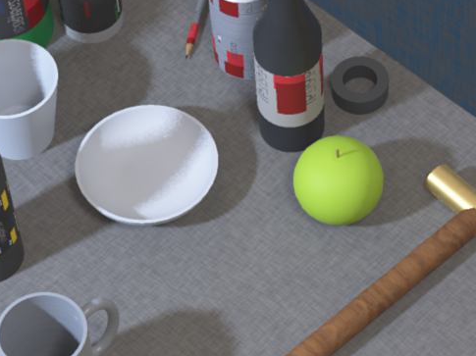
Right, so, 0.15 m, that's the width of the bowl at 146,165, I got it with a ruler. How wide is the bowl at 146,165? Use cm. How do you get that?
Real size ≈ 15.0 cm (from the question)
Answer: 15.0 cm
